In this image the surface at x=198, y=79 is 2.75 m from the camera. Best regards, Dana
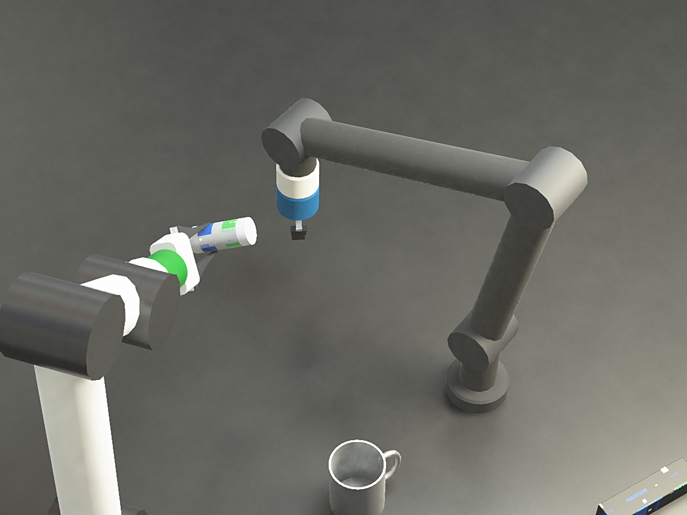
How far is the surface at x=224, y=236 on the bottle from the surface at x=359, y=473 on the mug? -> It comes to 0.44 m.
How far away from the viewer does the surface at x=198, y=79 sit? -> That's 2.75 m.
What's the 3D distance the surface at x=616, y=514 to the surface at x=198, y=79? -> 1.28 m
